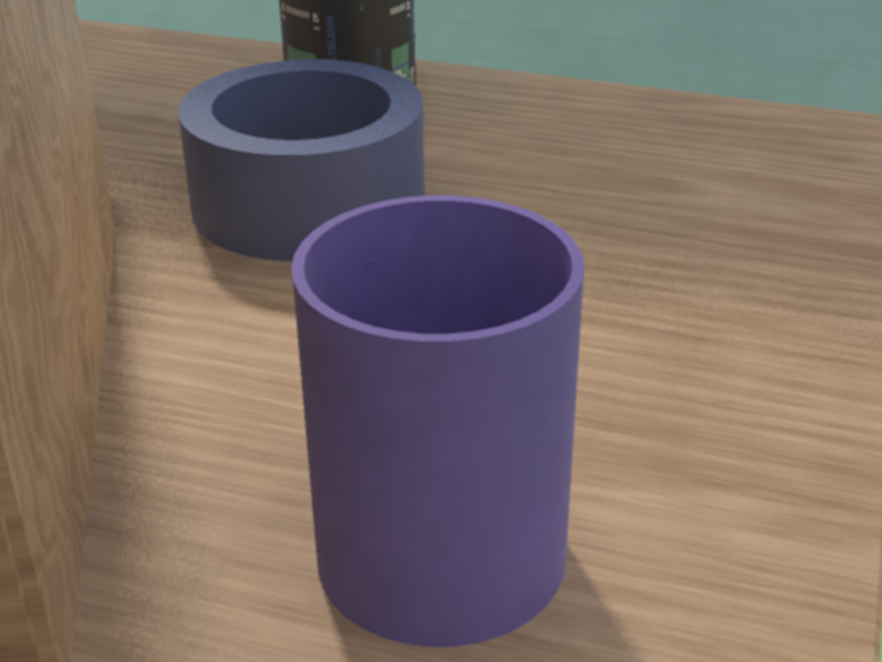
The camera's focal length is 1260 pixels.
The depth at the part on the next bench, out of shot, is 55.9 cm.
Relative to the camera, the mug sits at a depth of 29.9 cm.
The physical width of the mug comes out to 7 cm.
